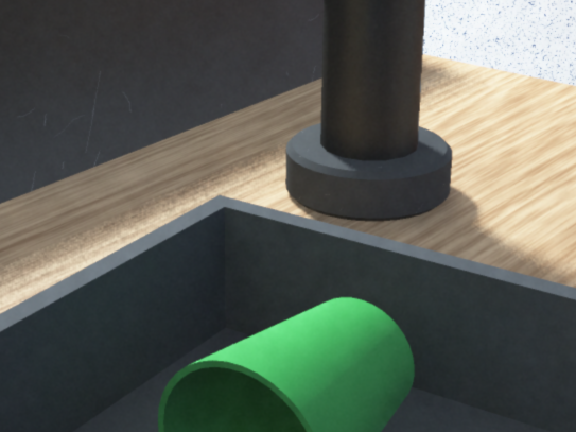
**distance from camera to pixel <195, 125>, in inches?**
45.9

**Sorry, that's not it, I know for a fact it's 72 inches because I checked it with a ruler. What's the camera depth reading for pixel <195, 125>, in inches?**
72

